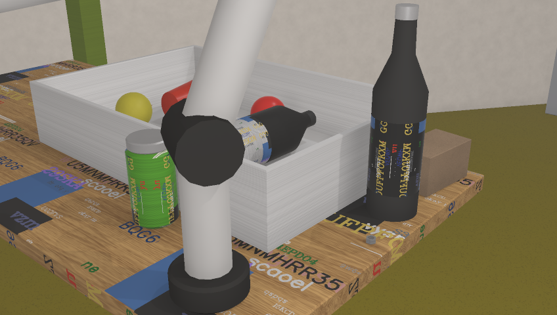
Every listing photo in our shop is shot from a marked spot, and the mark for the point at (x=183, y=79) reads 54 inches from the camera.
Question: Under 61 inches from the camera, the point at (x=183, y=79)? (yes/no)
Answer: Yes

